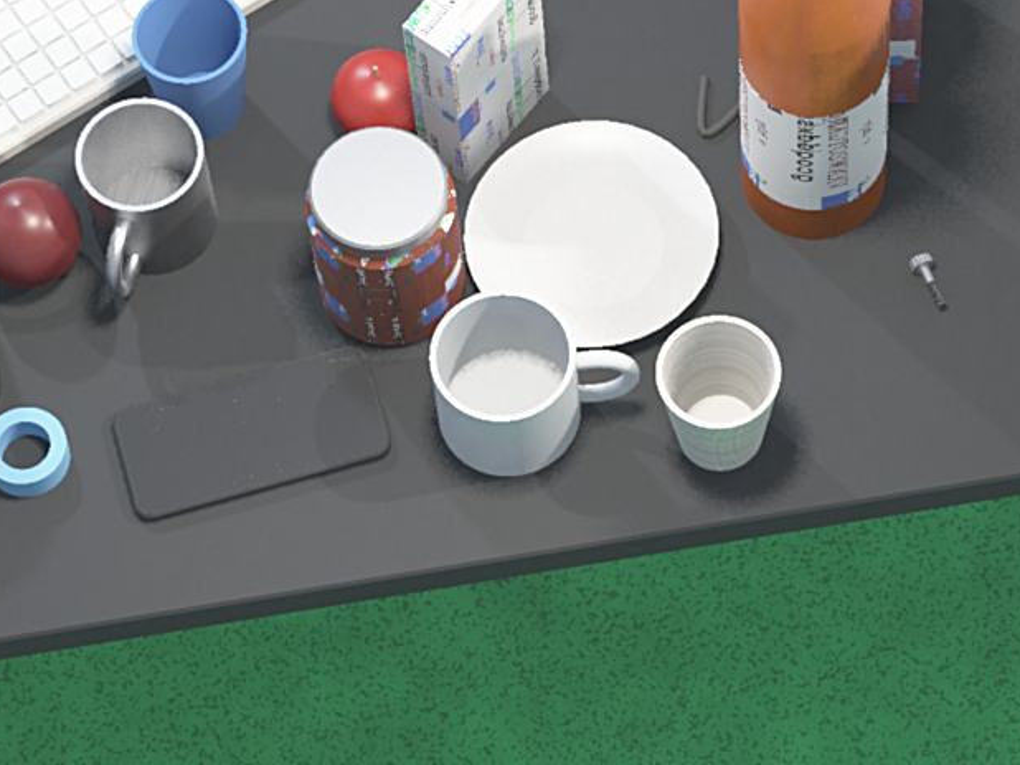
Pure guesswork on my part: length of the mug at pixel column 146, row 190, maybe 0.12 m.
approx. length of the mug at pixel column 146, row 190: 0.11 m
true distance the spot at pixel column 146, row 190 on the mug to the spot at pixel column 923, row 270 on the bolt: 0.48 m
